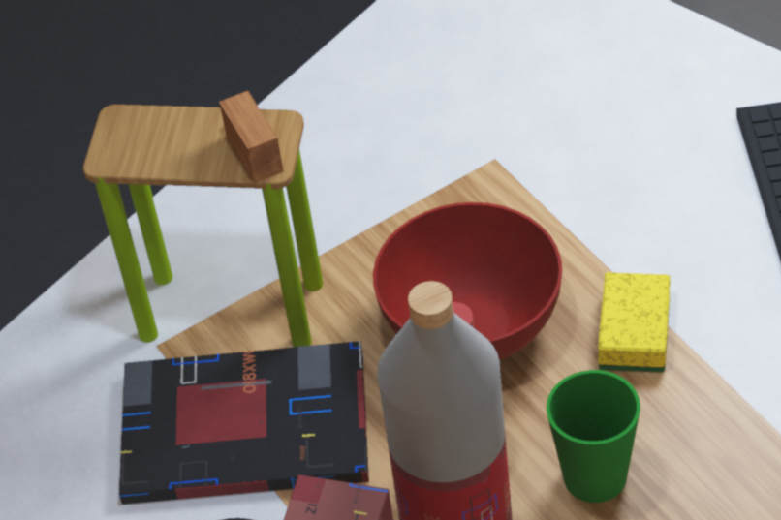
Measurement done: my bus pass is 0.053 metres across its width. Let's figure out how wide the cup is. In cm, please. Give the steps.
Distance from the camera ≈ 168.0 cm
Edge pixels: (552, 436), (635, 436)
Size in pixels = 635 − 552 = 83 px
Focal length ≈ 2160 px
Actual size = distance from the camera × size in pixels / focal length = 168.0 × 83 / 2160 = 6.5 cm
